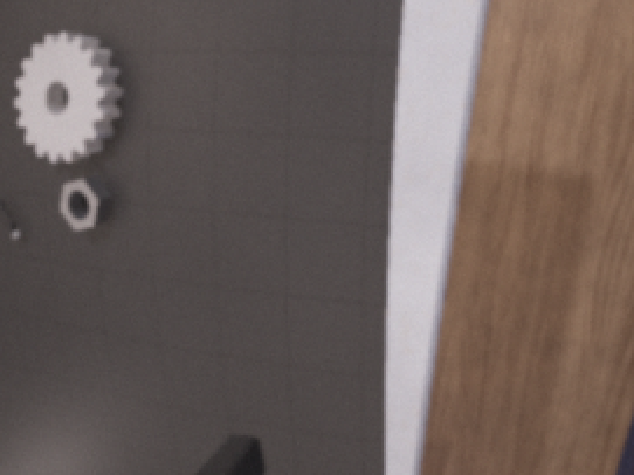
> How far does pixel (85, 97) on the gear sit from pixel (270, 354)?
126 mm
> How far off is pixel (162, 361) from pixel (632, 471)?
987 mm
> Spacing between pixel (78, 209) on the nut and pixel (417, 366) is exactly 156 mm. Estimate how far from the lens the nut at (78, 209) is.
249 mm
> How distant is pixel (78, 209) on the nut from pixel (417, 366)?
156 mm
